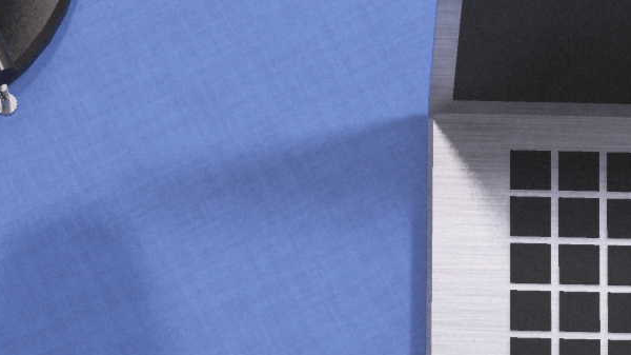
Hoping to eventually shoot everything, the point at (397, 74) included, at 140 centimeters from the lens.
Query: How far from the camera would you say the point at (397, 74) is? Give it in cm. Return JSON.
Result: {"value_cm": 139.1}
